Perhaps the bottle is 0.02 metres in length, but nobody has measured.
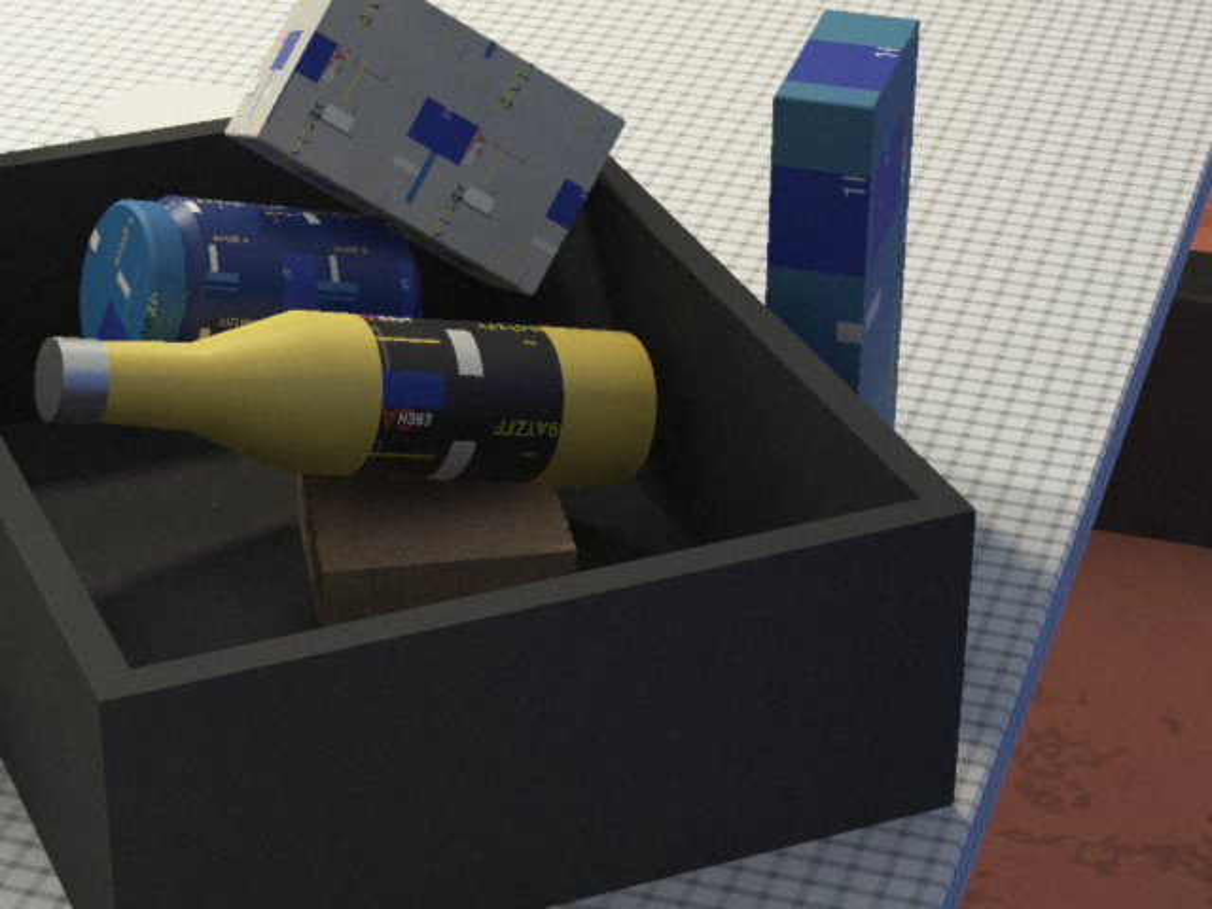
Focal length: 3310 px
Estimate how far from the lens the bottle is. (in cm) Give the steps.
Actual size ≈ 23.5 cm
Endpoints: (37, 376), (655, 413)
Size in pixels = √((655 - 37)² + (413 - 376)²) = 619 px
Depth = focal length · actual size / size in pixels = 3310 · 23.5 / 619 = 125.7 cm
